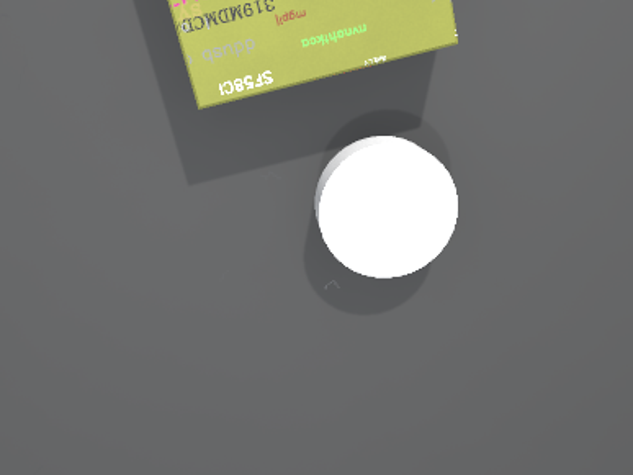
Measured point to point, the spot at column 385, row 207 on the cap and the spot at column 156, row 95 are 0.08 metres apart.
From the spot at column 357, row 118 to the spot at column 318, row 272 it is 0.06 metres.
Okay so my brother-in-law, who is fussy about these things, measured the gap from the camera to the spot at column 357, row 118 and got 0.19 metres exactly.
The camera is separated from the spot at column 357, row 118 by 0.19 metres.
